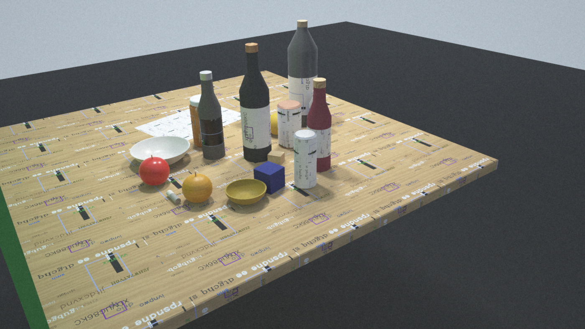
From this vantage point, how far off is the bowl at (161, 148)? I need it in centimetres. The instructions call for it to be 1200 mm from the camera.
About 130.4 cm.
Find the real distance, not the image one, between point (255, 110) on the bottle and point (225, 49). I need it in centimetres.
Estimated: 481.9 cm.
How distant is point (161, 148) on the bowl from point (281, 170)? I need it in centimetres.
Just about 39.8 cm.
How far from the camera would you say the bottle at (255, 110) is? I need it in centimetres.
The depth is 117.6 cm.
